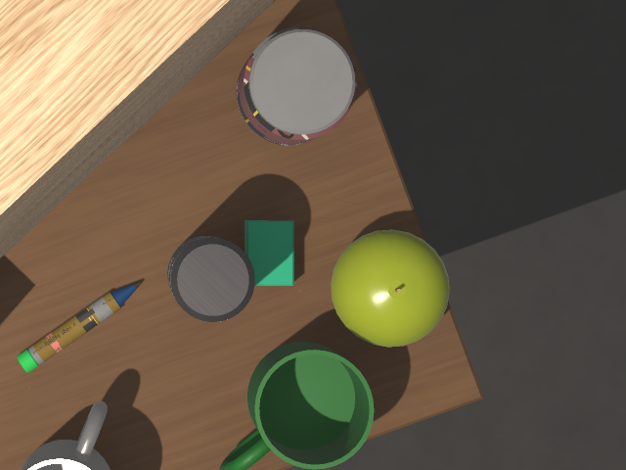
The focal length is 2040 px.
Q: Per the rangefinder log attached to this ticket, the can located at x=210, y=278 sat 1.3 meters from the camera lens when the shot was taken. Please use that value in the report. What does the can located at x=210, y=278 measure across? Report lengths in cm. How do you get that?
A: Distance from the camera = 130.0 cm, as given
Edges: (167, 279), (254, 279)
Span in pixels = 254 − 167 = 87 px
Real span = distance from the camera × span in pixels / focal length = 130.0 × 87 / 2040 = 5.5 cm
